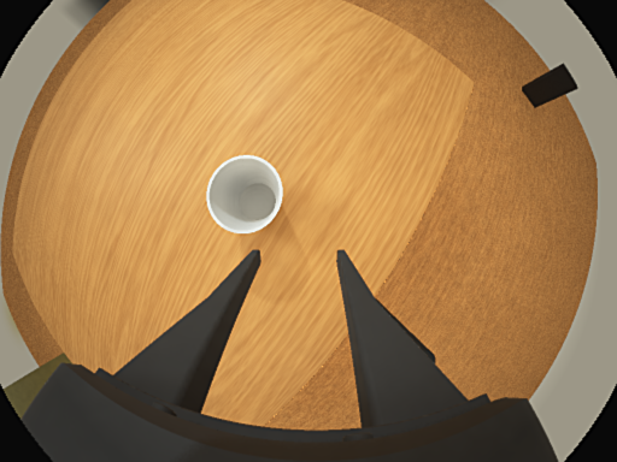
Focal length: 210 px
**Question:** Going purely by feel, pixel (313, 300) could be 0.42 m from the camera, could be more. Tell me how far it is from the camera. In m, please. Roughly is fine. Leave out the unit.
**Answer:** 0.3

